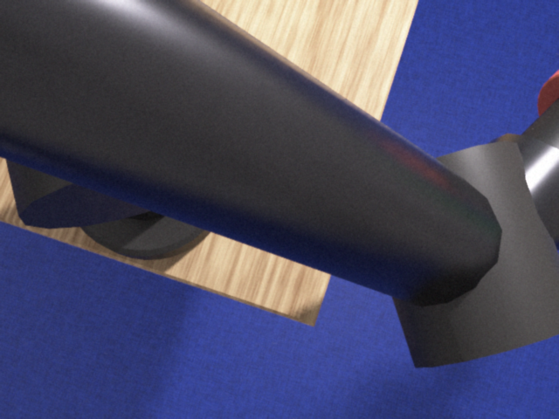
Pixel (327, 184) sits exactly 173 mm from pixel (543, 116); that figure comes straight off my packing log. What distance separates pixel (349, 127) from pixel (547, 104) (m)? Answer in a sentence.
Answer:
A string stretched from pixel (349, 127) to pixel (547, 104) would measure 0.187 m.
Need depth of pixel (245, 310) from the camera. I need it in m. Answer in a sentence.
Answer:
Pixel (245, 310) has a depth from the camera of 1 m.
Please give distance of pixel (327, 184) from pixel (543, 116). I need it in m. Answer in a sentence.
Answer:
As the crow flies, pixel (327, 184) to pixel (543, 116) is 0.173 m.
